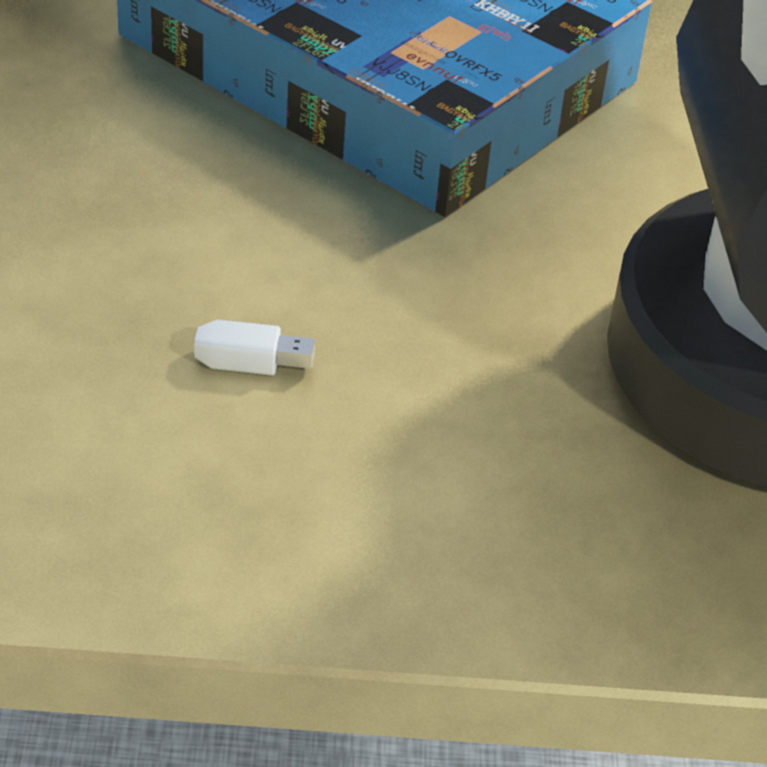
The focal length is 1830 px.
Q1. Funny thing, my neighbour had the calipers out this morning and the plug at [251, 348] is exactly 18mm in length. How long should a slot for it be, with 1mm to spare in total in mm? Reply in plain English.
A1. That would be 19mm.

